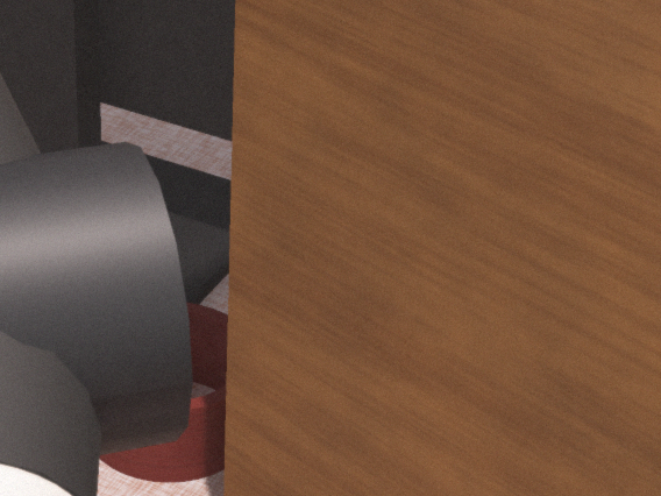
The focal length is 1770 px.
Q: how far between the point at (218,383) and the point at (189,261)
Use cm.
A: 11.1 cm
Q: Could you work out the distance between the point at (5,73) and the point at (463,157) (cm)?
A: 43.2 cm
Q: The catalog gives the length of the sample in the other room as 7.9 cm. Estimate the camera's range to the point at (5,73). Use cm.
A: 100.9 cm
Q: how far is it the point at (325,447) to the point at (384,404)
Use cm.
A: 5.3 cm
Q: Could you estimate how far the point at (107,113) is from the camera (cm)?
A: 120.7 cm
